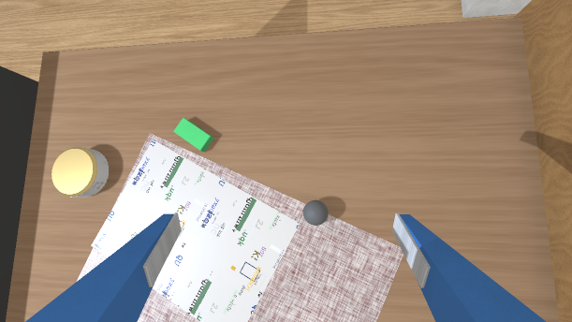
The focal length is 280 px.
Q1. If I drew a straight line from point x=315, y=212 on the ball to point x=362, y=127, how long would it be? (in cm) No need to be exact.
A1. roughly 16 cm

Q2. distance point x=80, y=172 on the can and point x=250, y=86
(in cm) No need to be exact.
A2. Around 32 cm.

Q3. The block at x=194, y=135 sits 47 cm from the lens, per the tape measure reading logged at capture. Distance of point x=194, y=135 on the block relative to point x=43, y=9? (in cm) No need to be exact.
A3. Straight line: 167 cm.

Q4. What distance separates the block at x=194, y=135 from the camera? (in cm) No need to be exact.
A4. It's 47 cm away.

